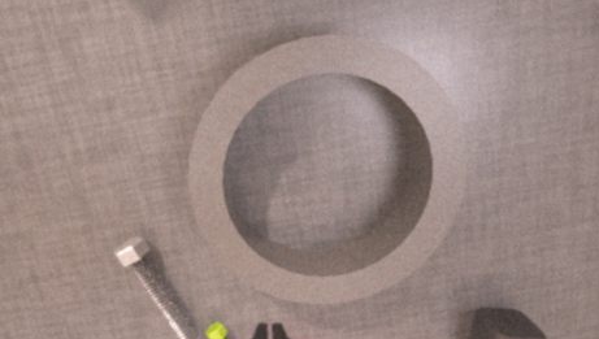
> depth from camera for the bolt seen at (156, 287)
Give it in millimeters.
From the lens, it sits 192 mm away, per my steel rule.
192 mm
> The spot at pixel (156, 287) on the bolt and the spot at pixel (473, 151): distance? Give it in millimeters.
140 mm
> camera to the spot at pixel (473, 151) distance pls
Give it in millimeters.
201 mm
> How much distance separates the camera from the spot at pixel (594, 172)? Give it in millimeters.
208 mm
